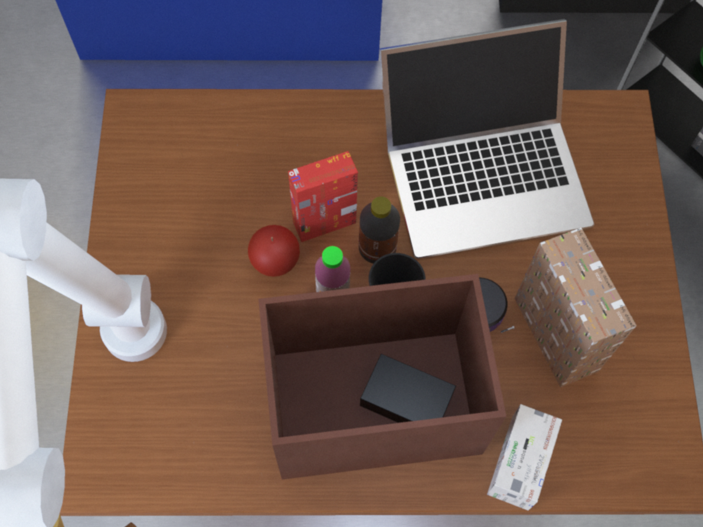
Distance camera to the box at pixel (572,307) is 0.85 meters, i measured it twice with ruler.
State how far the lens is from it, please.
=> The depth is 0.85 meters.
